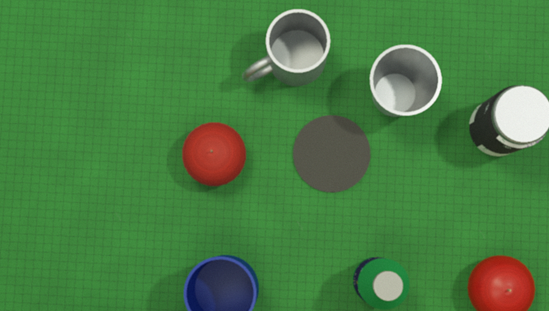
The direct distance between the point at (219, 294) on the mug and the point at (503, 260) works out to 12.9 inches.
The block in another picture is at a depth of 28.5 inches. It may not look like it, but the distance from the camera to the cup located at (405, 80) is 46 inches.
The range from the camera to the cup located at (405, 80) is 46 inches.
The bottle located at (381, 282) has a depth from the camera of 39.9 inches.
